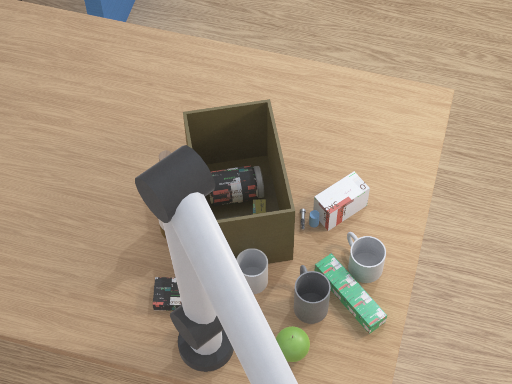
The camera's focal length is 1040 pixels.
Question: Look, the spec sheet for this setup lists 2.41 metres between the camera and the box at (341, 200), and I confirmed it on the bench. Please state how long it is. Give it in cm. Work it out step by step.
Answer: Depth: about 241.0 cm (given)
Edges: (319, 214), (366, 184)
Size in pixels = sqrt((366 - 319)^2 + (214 - 184)^2) = 56 px
Actual size = depth * size in pixels / focal length = 241.0 * 56 / 1040 = 13.0 cm
